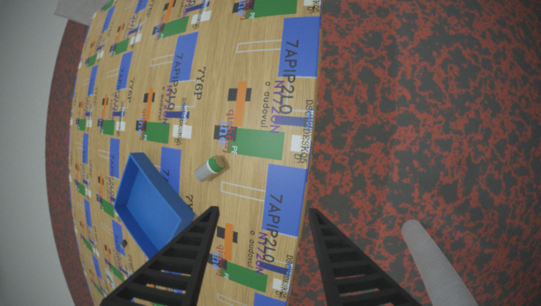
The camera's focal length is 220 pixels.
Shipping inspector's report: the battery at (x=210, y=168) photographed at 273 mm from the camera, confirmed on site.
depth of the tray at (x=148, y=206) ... 349 mm
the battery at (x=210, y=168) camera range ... 273 mm
